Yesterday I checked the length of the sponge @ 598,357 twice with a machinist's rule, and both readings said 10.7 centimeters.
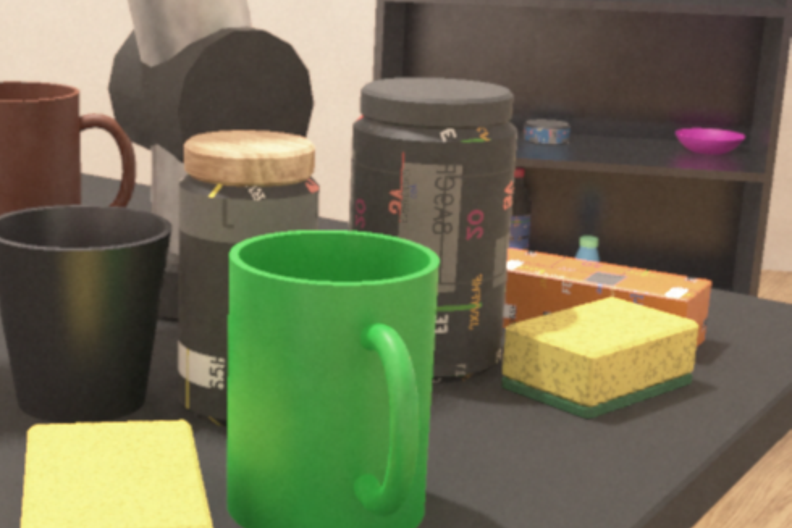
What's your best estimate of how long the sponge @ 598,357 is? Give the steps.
Physical span = 10.7 cm (from the question)
There's nothing to calculate: the length is 10.7 cm.
